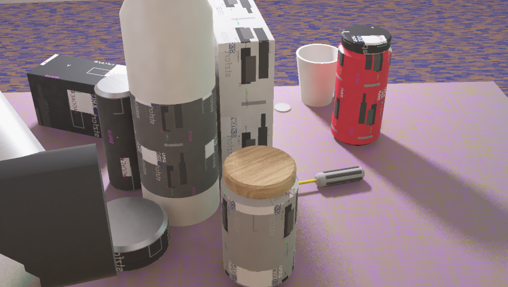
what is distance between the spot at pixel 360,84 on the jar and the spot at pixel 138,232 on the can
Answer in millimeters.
Somewhere around 328 millimetres.
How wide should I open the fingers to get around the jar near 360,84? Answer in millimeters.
64 millimetres wide.
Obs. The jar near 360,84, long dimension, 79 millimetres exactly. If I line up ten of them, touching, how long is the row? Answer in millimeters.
Going by the figure you gave, it's 790 millimetres.
